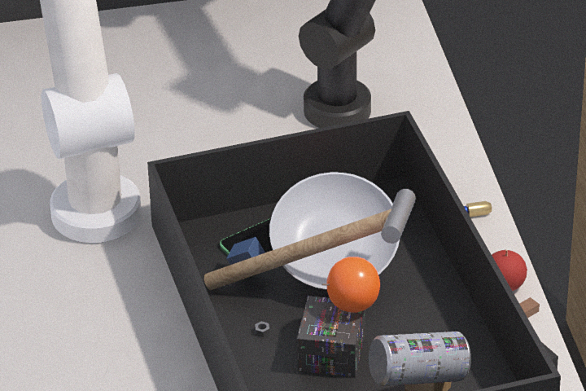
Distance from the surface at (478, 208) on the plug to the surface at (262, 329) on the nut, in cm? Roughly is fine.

41 cm

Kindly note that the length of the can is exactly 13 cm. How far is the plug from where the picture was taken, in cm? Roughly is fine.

336 cm

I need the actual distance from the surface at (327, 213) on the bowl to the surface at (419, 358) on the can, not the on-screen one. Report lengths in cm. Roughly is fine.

37 cm

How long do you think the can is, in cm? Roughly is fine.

13 cm

